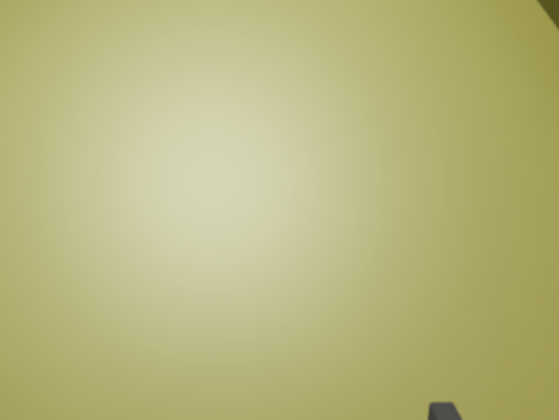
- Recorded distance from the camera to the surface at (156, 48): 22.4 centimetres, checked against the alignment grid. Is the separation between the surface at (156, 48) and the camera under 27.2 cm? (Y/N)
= Y
